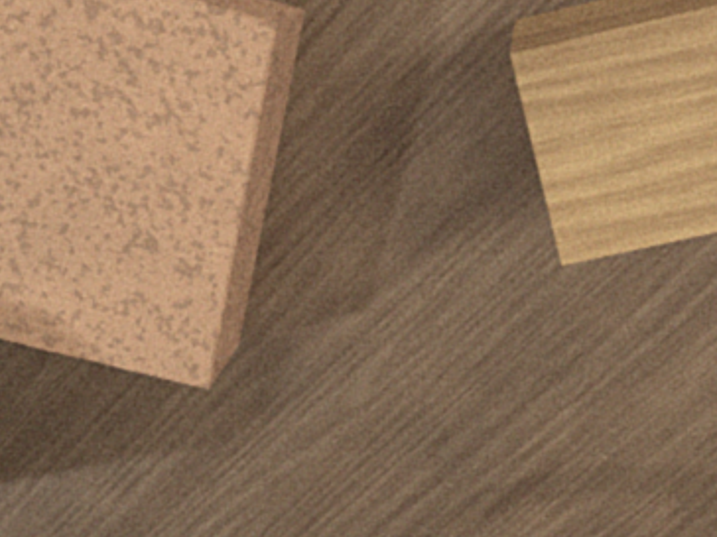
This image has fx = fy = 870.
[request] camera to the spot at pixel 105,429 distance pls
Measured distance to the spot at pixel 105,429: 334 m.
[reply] About 334 millimeters, going by the photo. Is 334 m a typo?
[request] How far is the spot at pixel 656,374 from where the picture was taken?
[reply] 287 millimeters
